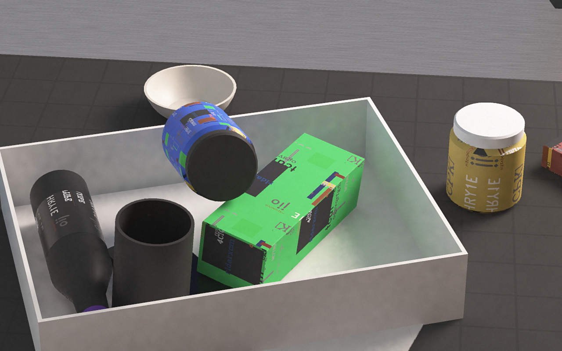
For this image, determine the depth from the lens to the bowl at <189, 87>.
196 centimetres.

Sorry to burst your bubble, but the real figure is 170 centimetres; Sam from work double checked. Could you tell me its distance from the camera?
170 centimetres.

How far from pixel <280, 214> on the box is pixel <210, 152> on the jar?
8 centimetres.

